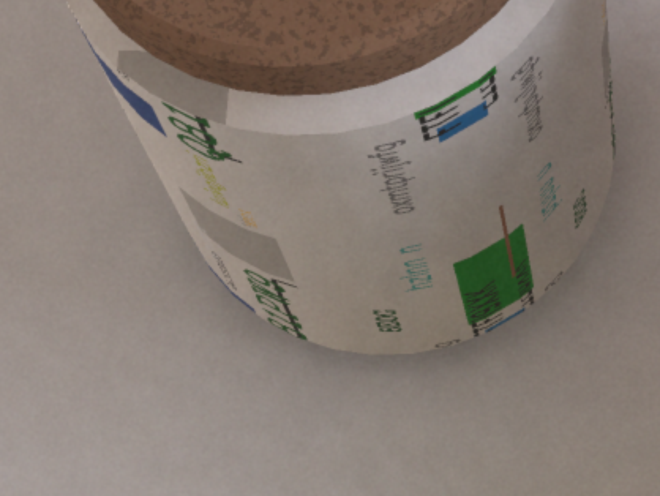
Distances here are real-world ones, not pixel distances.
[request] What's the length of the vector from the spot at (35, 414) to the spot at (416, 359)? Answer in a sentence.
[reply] A string stretched from the spot at (35, 414) to the spot at (416, 359) would measure 74 mm.
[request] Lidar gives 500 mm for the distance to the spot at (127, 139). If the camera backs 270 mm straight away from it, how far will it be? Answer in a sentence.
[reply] That comes to 770 mm.
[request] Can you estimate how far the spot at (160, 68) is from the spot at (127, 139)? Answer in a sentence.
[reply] The Euclidean distance from the spot at (127, 139) to the spot at (160, 68) measures 126 mm.
